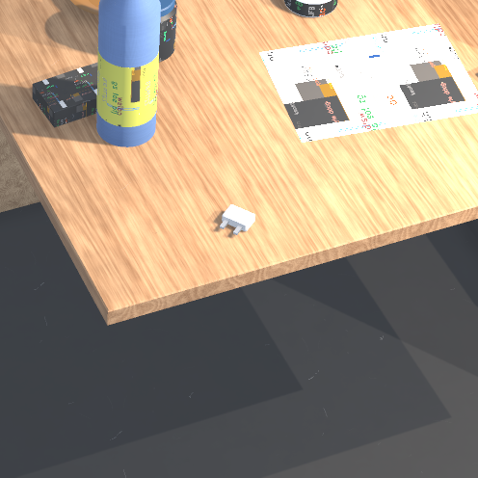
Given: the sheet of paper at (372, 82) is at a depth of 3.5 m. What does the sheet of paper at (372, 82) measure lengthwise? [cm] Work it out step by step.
Distance from the camera ≈ 350.0 cm (given)
Edge pixels: (280, 97), (463, 67)
Span in pixels = sqrt((463 - 280)^2 + (97 - 67)^2) = 185 px
Focal length ≈ 2310 px
Real span = distance from the camera * span in pixels / focal length = 350.0 * 185 / 2310 = 28.0 cm
